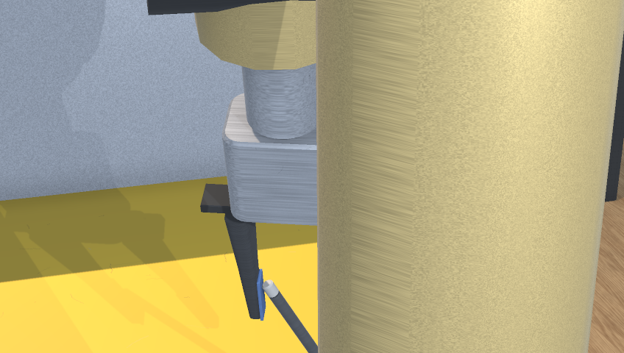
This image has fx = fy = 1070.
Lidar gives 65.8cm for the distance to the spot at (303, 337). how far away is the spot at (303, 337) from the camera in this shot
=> 65.8cm
